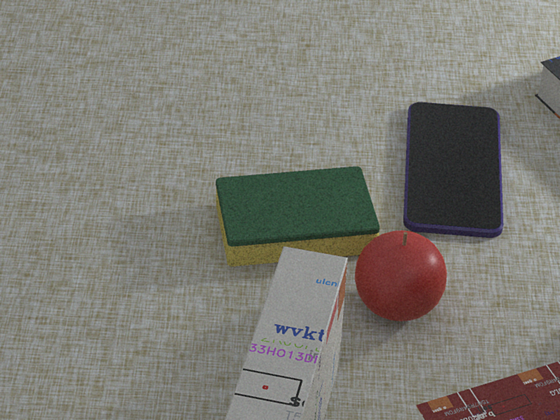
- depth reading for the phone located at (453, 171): 109 centimetres
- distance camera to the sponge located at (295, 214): 102 centimetres
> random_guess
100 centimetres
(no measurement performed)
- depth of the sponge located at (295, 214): 102 centimetres
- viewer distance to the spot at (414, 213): 105 centimetres
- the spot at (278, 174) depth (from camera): 105 centimetres
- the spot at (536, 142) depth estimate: 113 centimetres
